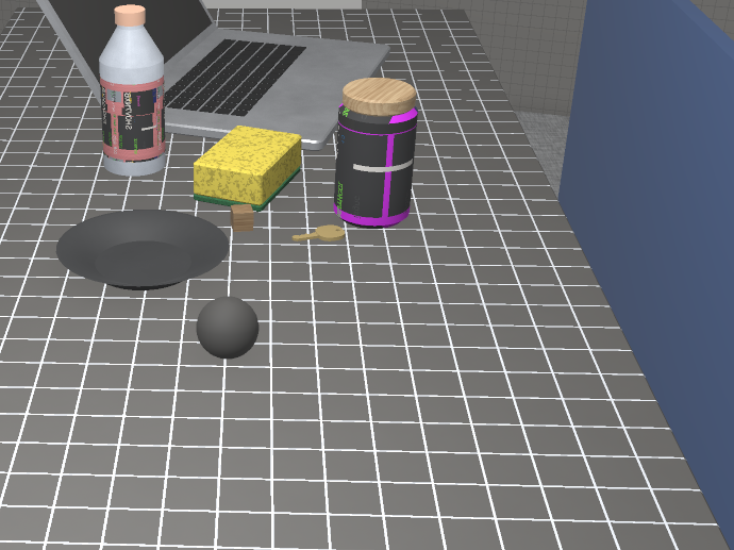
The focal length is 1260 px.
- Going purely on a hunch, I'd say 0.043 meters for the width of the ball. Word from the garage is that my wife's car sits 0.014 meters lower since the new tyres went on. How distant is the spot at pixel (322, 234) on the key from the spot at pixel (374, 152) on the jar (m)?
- 0.088 meters
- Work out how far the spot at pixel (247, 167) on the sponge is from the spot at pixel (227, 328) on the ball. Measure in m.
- 0.3 meters
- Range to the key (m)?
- 1.154 meters
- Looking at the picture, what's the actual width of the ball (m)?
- 0.047 meters
